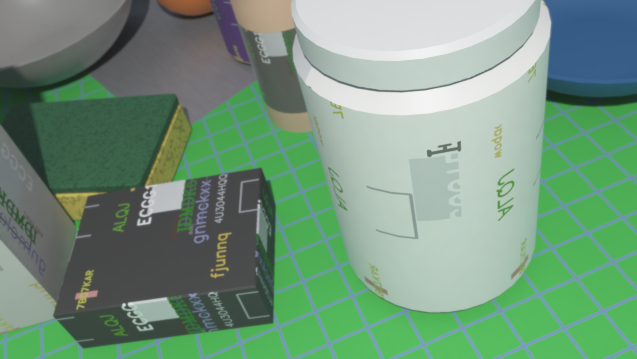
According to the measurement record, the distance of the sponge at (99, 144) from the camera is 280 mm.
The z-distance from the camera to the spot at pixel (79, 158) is 276 mm.
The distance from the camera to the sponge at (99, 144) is 280 mm.
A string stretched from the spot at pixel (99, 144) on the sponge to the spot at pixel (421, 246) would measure 158 mm.
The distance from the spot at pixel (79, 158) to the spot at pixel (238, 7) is 94 mm.
